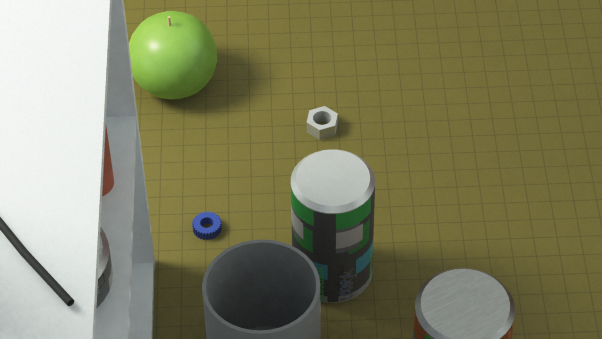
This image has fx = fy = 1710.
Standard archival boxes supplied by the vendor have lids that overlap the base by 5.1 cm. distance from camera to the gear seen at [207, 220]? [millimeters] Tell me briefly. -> About 1456 millimetres.
